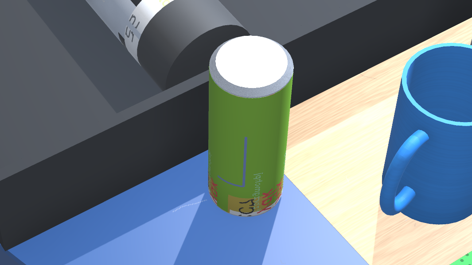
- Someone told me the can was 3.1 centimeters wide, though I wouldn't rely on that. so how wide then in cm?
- I'd put it at 5.2 centimeters.
